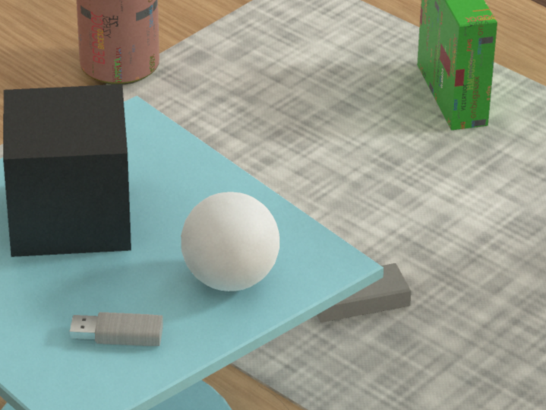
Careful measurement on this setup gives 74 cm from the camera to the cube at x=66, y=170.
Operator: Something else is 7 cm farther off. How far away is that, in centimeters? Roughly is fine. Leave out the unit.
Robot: 81
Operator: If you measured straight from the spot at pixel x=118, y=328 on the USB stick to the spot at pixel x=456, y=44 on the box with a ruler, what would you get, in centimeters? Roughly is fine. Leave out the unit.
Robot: 31
